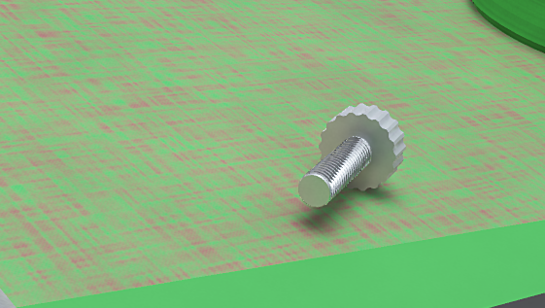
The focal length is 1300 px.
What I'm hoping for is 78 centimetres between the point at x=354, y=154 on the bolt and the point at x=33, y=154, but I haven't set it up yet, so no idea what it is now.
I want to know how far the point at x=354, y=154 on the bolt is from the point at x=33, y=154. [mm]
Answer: About 89 mm.
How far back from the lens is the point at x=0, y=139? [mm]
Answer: The camera is 353 mm from the point at x=0, y=139.
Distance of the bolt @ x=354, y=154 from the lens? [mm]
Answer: Maybe 368 mm.
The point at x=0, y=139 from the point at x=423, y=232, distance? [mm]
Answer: Roughly 121 mm.
